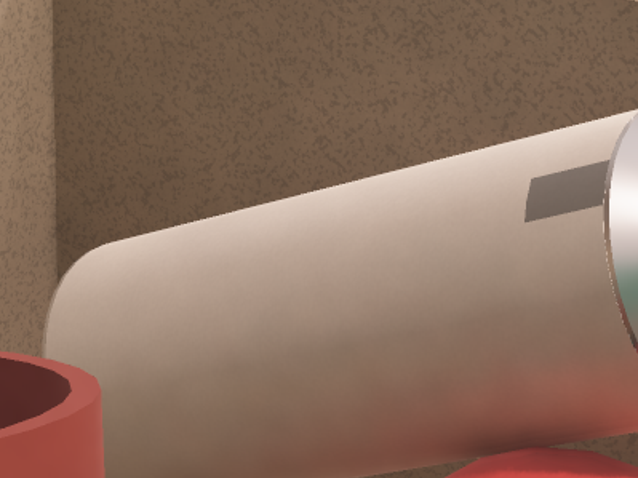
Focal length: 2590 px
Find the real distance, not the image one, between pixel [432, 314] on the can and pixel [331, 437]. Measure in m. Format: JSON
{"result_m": 0.036}
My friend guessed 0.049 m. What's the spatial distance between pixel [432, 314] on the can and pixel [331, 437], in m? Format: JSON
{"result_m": 0.036}
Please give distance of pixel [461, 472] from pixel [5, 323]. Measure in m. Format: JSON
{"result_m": 0.185}
